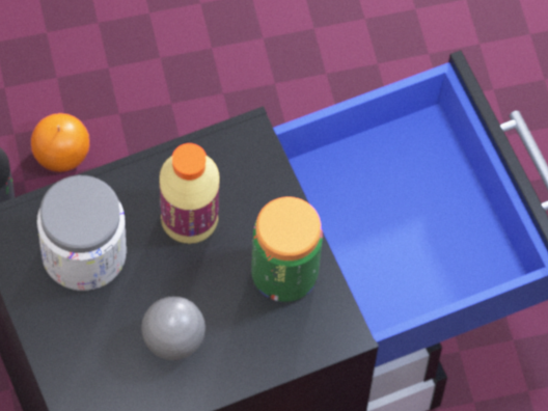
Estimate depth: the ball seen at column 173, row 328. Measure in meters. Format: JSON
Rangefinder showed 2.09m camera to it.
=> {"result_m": 2.09}
